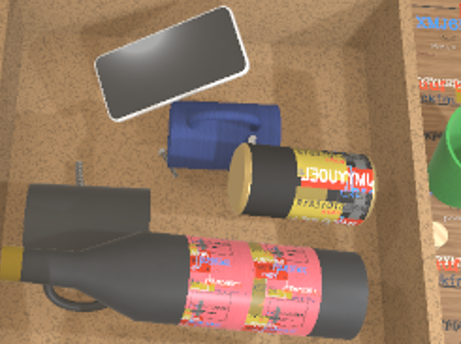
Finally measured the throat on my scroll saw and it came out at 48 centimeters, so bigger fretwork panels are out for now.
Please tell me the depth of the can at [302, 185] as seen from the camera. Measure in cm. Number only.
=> 74.5
